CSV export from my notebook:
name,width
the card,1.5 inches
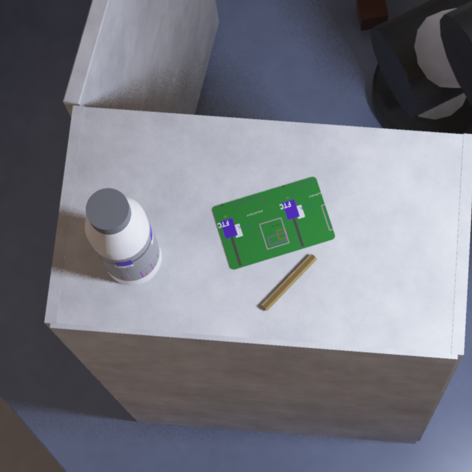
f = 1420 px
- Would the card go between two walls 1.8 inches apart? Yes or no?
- yes
